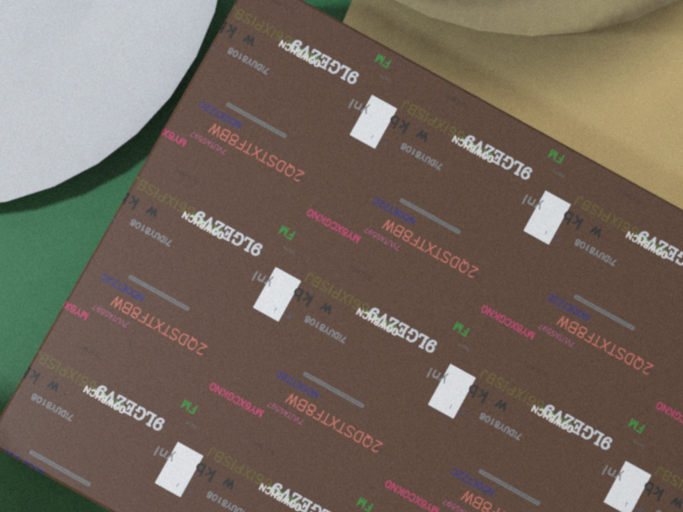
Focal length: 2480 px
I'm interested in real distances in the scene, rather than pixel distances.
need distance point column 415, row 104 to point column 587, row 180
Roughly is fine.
Around 6 centimeters.
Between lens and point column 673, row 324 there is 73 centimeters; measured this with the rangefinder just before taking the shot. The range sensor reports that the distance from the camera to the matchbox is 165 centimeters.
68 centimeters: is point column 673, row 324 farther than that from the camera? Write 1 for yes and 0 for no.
1
